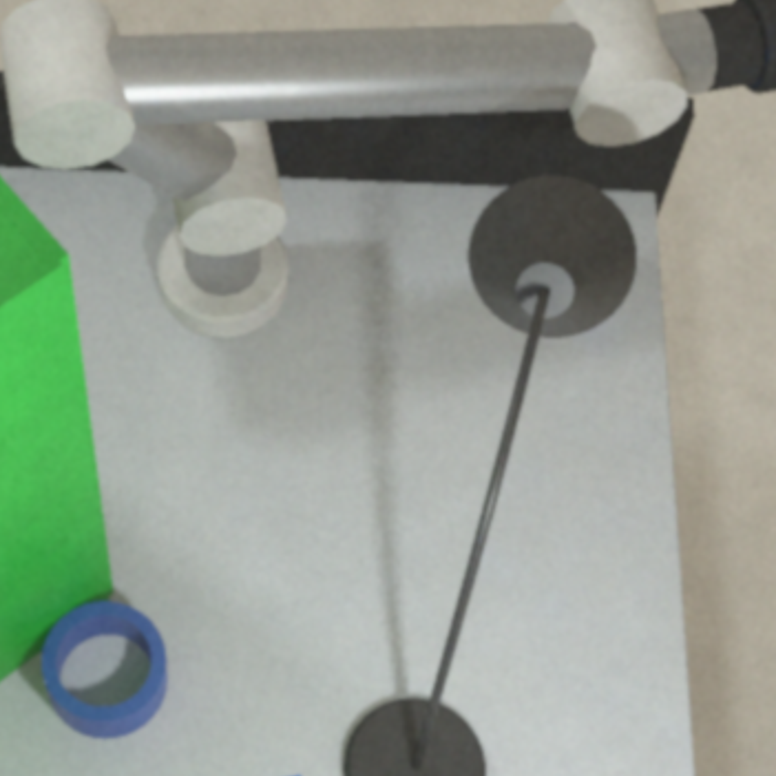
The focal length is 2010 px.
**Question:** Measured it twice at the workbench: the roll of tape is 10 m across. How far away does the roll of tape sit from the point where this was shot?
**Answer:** around 164 cm

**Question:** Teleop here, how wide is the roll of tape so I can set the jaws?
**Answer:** About 10 cm, going by the photo. Is 10 m a typo?

